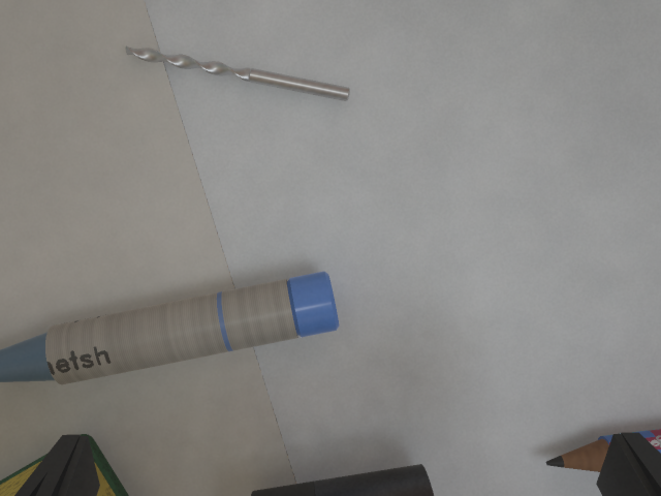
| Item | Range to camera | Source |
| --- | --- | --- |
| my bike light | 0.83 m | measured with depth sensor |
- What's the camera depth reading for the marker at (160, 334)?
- 0.17 m
